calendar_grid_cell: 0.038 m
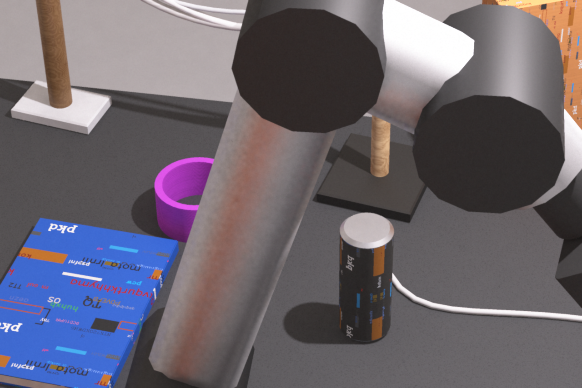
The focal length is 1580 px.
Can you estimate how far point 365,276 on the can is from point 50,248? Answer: 0.369 m or so.
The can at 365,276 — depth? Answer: That's 1.543 m.
